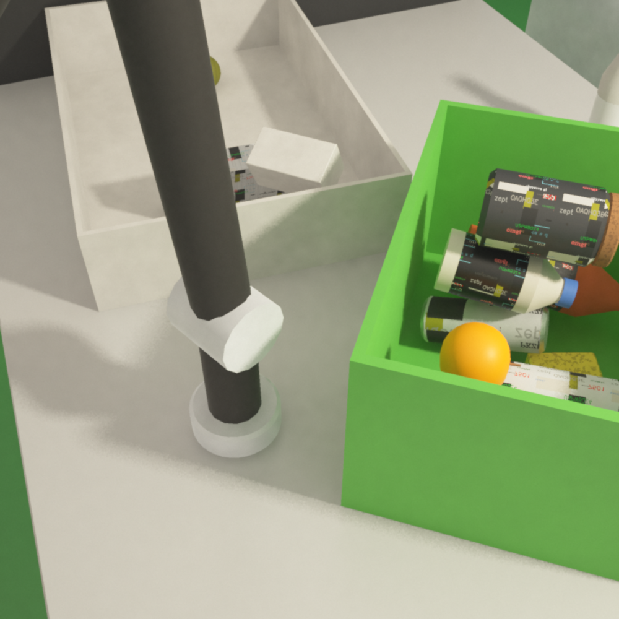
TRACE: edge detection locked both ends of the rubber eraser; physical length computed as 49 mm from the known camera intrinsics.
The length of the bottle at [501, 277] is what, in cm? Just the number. 14.2
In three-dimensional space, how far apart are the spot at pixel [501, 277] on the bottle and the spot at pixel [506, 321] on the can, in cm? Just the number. 6.7
